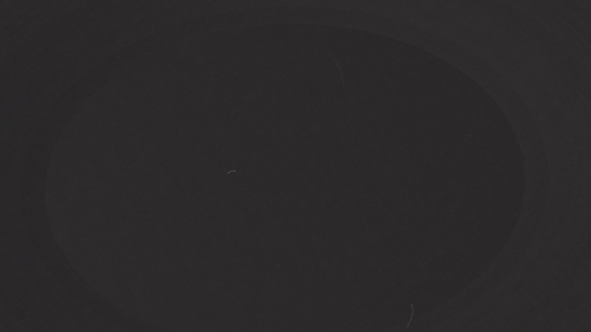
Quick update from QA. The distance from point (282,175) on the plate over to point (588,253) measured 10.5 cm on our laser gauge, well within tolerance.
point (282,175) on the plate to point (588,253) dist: 10.5 cm
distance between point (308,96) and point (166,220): 7.5 cm
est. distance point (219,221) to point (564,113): 12.1 cm
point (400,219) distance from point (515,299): 5.3 cm
